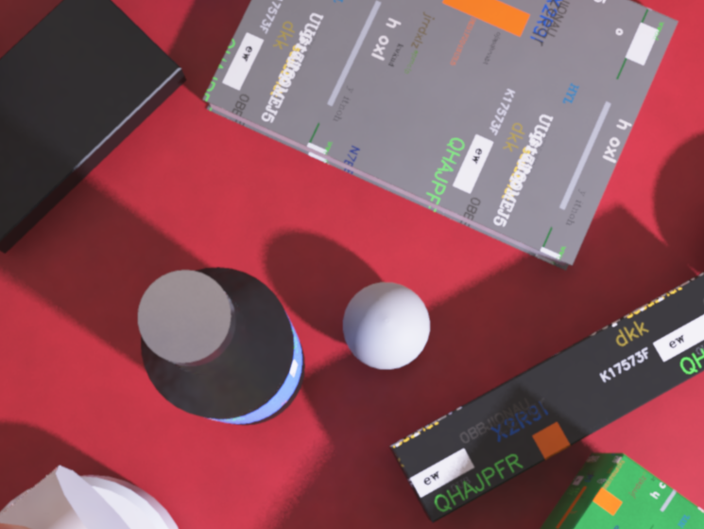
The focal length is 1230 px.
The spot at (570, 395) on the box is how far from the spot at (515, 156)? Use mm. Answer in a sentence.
Going straight from the spot at (570, 395) on the box to the spot at (515, 156) covers 124 millimeters.
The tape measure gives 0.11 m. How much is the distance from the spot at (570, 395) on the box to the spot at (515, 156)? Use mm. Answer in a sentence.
From the spot at (570, 395) on the box to the spot at (515, 156) it is 110 millimeters.
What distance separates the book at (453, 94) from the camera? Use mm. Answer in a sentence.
Relative to the camera, the book at (453, 94) sits at a depth of 554 millimeters.
